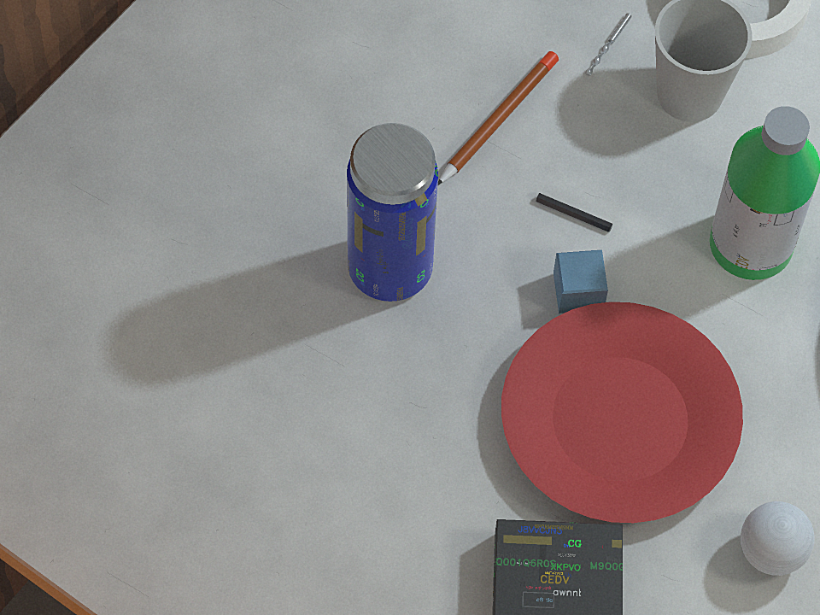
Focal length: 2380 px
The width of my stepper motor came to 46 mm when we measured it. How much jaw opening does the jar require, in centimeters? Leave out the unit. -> 6
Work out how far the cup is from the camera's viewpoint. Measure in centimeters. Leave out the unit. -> 175
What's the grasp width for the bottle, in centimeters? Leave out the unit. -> 6
